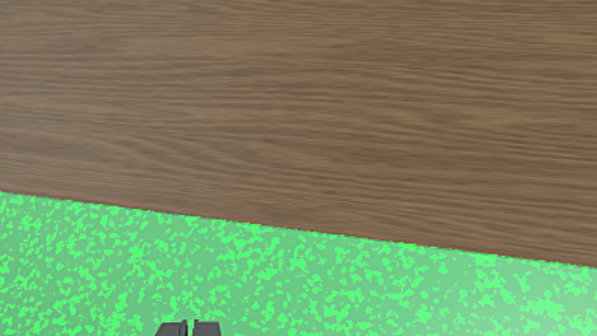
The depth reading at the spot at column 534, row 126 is 49.5 inches.
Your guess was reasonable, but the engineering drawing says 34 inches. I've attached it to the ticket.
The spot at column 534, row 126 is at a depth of 34 inches.
